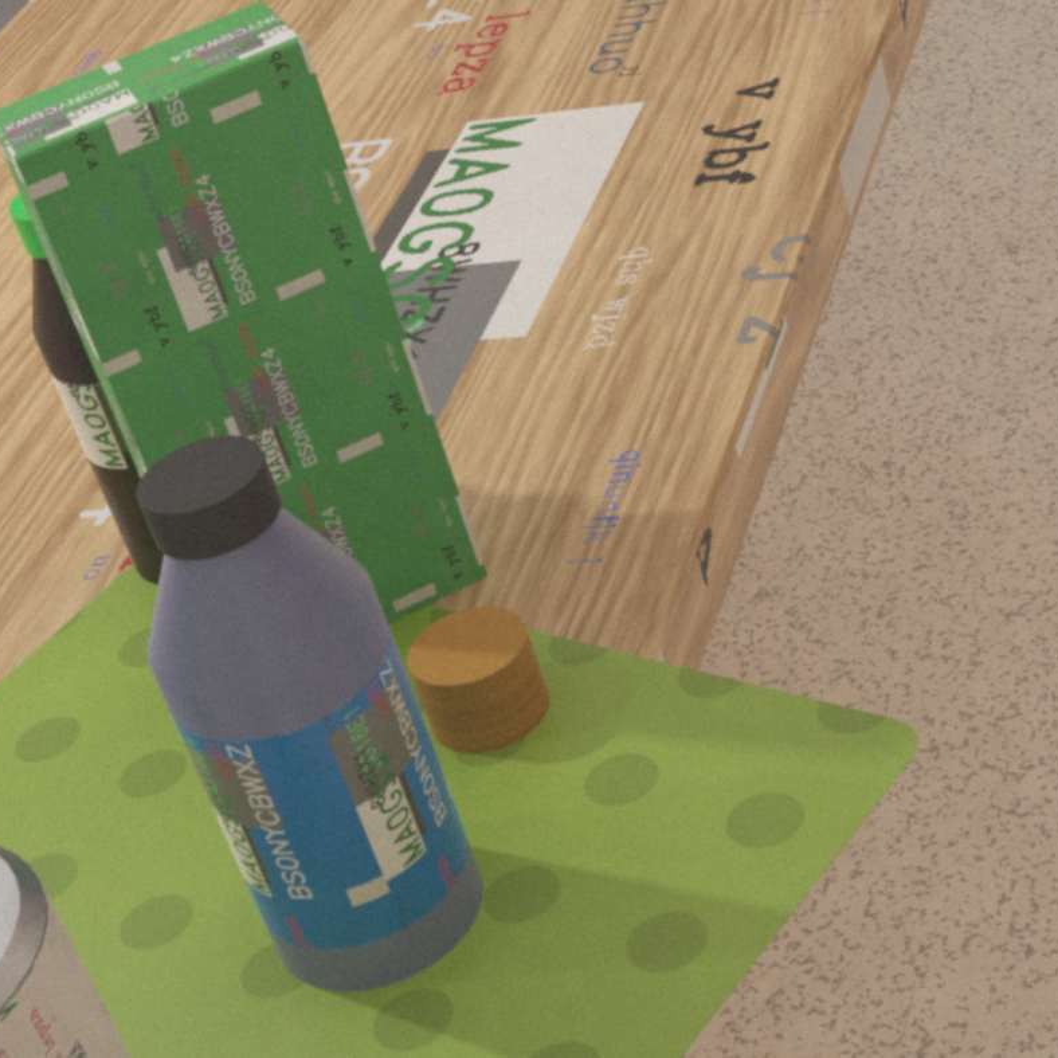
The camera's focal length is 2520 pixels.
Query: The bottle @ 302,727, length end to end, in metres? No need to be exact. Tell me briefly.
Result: Approximately 0.14 meters.
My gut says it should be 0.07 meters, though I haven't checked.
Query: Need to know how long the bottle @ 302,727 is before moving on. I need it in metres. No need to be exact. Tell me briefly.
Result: My estimate is 0.14 meters.
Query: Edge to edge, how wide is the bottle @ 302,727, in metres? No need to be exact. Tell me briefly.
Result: My estimate is 0.05 meters.
